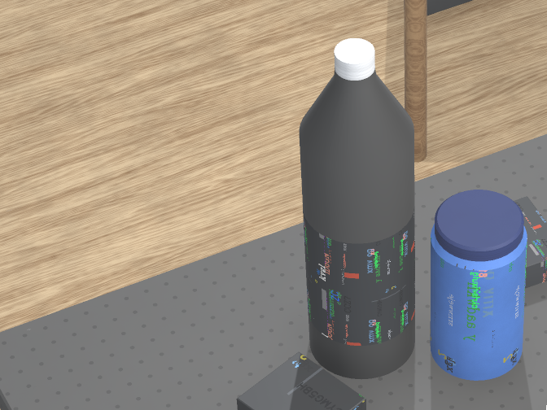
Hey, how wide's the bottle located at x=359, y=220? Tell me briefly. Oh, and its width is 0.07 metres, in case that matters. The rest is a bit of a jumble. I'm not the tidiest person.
The span of the bottle located at x=359, y=220 from edge to edge is 0.07 metres.
